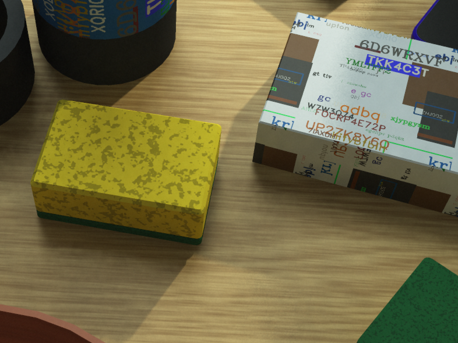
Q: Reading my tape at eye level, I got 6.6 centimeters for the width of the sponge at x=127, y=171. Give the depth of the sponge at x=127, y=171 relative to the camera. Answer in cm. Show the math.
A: True span = 6.6 cm (as stated)
Edge pixels: (113, 230), (134, 111)
Span in the image = sqrt((134 - 113)^2 + (230 - 111)^2) = 121 px
Focal length ≈ 860 px
Depth = focal length * true span / span in the image = 860 * 6.6 / 121 = 46.9 cm
